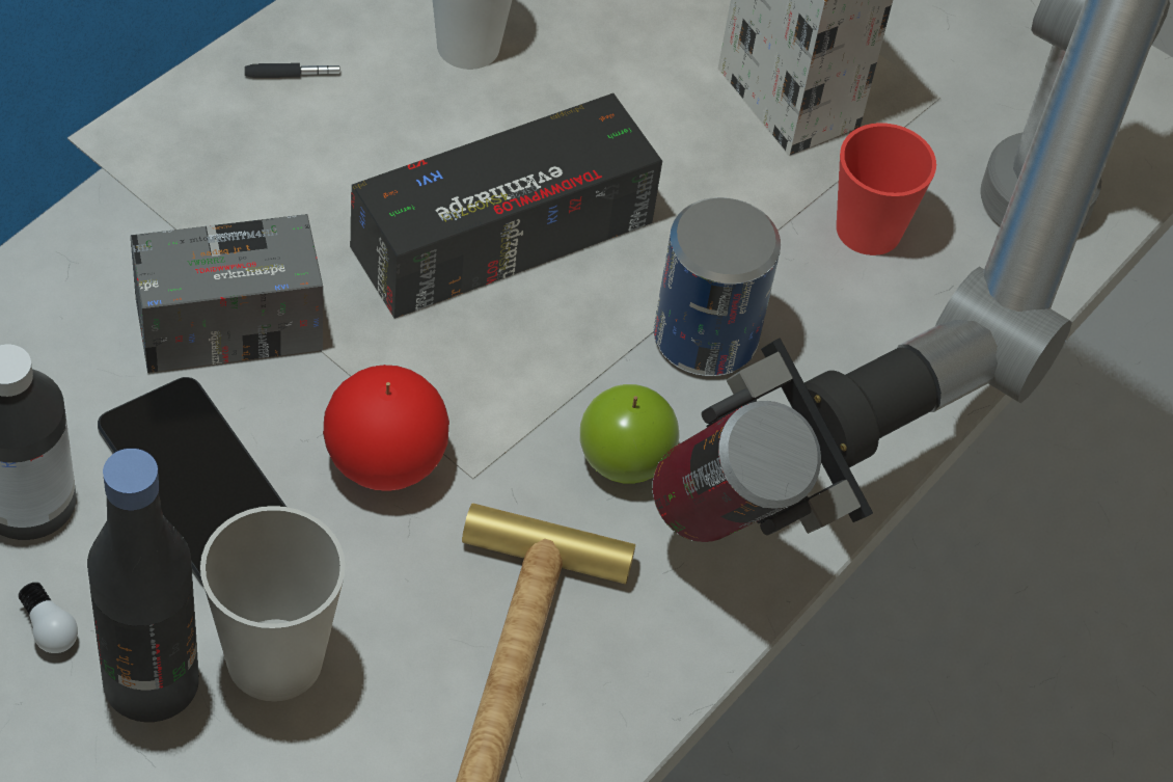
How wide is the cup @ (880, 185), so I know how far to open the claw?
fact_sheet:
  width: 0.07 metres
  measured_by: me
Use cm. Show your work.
Actual span = 7.0 cm, as given
Answer: 7.0 cm
